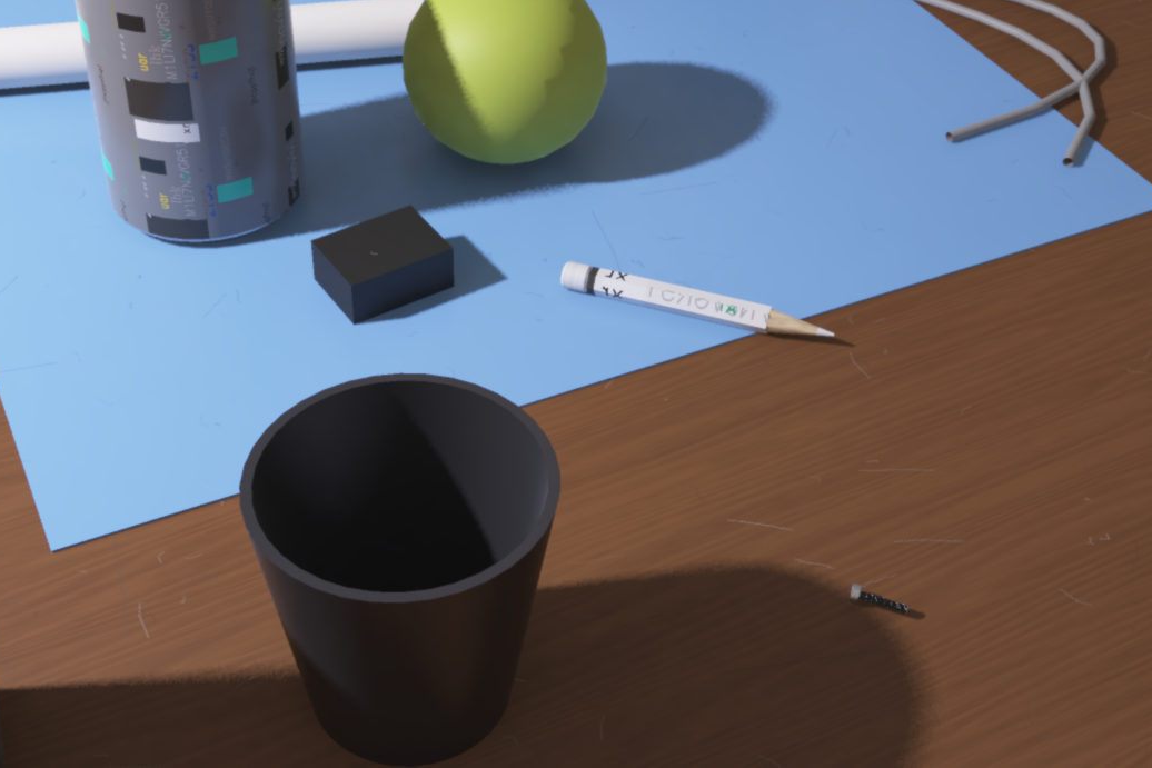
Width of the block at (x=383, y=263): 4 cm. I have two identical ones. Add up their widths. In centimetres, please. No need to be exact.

8

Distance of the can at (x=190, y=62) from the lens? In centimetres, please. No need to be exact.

50

